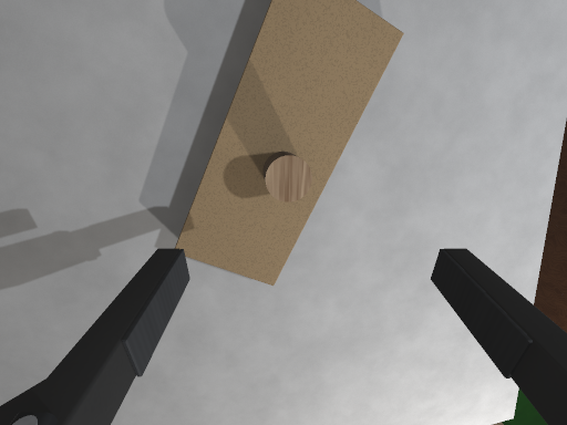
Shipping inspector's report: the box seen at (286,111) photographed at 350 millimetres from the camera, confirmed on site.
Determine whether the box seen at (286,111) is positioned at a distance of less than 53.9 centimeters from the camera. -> Yes.
